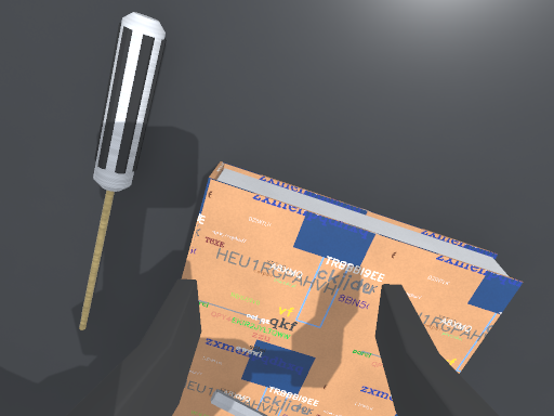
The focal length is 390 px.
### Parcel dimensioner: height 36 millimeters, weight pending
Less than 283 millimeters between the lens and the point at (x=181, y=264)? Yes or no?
yes

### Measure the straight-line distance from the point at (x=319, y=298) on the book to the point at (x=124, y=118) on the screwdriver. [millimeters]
About 102 millimeters, straight-line.

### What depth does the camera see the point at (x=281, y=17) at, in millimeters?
Estimated at 141 millimeters.

